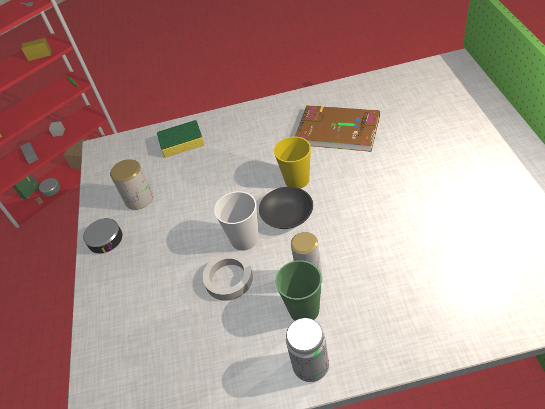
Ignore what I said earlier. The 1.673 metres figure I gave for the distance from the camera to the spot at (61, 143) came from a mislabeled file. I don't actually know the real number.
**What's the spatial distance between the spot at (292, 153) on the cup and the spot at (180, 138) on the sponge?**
0.328 metres

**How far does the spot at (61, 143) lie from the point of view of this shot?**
2.318 metres

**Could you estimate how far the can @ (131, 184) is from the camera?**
1.28 metres

